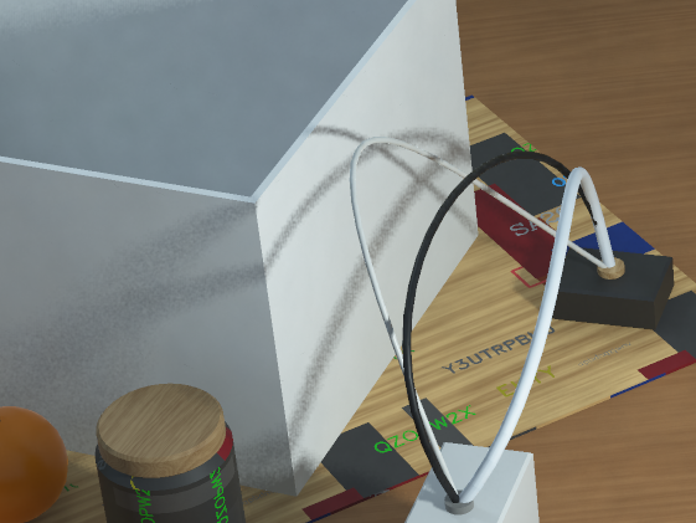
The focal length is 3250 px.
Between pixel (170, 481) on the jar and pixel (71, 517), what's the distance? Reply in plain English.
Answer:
As the crow flies, pixel (170, 481) on the jar to pixel (71, 517) is 0.16 metres.
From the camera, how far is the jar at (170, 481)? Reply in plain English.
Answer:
In camera coordinates, the jar at (170, 481) has a depth of 1.9 metres.
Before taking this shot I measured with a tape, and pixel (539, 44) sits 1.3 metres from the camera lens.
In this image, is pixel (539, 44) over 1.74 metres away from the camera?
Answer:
No.
